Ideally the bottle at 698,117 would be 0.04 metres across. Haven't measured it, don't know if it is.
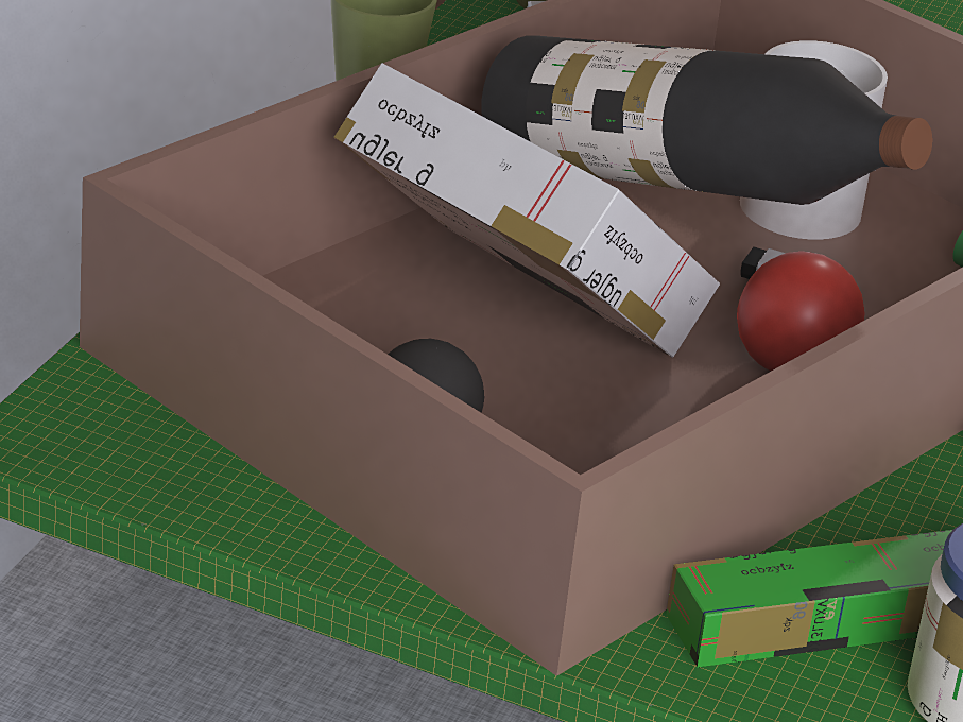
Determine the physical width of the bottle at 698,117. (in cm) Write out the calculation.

Depth ≈ 167.4 cm
Edge pixels: (700, 191), (714, 50)
Size in pixels = sqrt((714 - 700)^2 + (191 - 50)^2) = 142 px
Focal length ≈ 2740 px
Physical size = depth * size in pixels / focal length = 167.4 * 142 / 2740 = 8.7 cm
